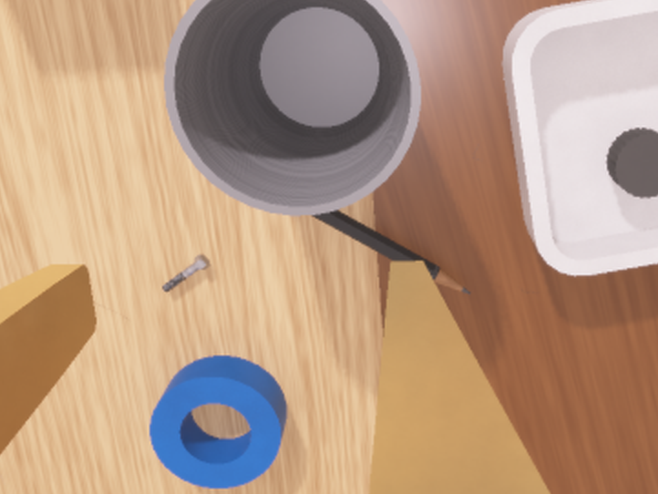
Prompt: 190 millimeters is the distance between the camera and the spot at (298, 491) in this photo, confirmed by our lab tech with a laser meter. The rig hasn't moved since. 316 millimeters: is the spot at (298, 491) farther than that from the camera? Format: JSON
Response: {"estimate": false}

